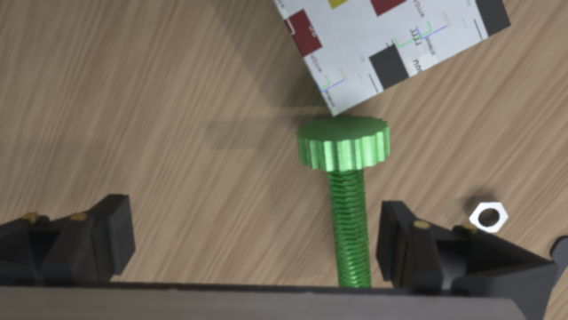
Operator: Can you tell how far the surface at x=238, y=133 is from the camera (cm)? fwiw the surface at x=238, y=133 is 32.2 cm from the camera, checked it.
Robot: 32.2 cm.
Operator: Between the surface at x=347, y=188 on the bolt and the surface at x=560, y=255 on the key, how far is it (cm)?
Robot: 19.6 cm.
